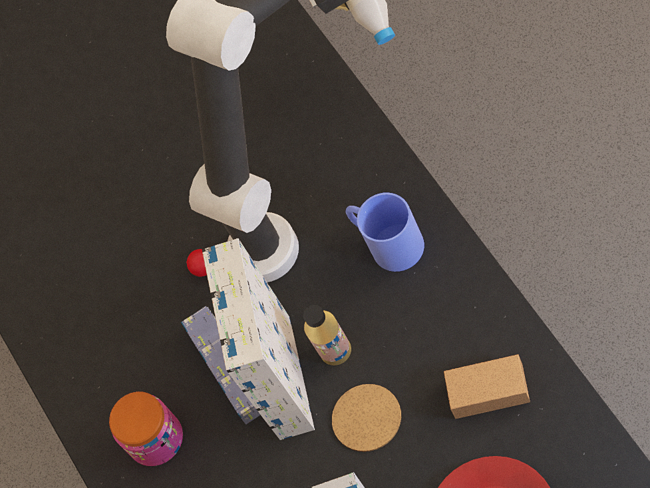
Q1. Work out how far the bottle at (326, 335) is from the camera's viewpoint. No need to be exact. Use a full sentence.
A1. The camera sees the bottle at (326, 335) at a depth of 2.7 m.

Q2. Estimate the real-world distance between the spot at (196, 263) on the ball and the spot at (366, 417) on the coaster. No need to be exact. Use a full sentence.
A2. The segment joining the spot at (196, 263) on the ball and the spot at (366, 417) on the coaster has a length of 0.4 m.

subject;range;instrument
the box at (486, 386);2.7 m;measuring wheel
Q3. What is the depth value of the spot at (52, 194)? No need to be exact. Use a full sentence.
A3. The spot at (52, 194) is at a depth of 3.1 m.

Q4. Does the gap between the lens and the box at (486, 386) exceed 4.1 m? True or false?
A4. false

